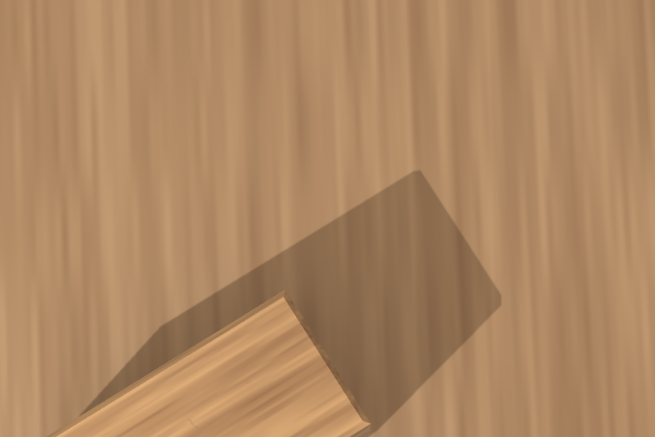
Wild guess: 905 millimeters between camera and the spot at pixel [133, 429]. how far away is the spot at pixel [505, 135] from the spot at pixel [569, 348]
approximately 54 millimeters
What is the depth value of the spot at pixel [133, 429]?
approximately 928 millimeters
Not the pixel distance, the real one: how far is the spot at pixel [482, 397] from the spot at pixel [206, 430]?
approximately 70 millimeters
